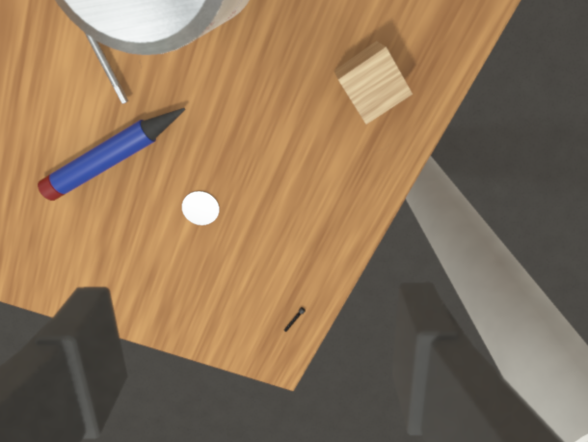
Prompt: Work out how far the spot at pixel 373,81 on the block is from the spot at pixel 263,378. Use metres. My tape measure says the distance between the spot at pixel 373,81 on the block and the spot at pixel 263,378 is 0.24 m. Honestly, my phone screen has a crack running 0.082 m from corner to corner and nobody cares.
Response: 0.24 m

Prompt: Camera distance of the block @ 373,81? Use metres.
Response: 0.243 m

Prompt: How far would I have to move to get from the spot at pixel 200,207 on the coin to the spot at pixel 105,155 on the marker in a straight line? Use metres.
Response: 0.064 m

